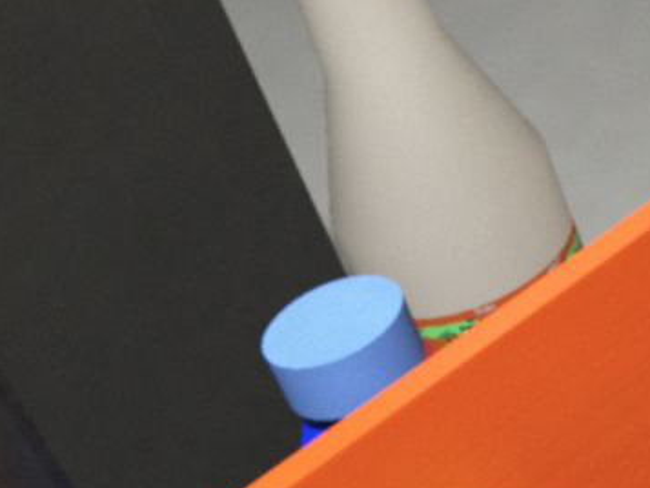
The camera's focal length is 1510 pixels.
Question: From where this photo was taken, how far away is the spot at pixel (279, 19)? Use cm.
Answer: Around 363.2 cm

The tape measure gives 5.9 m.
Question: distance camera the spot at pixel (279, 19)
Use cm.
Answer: 590 cm

